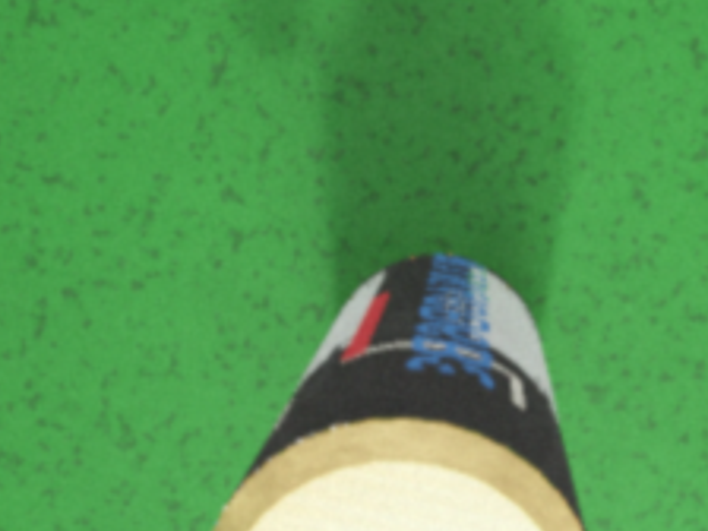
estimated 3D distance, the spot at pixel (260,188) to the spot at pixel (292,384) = 5 cm
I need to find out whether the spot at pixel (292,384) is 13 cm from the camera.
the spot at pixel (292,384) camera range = 26 cm
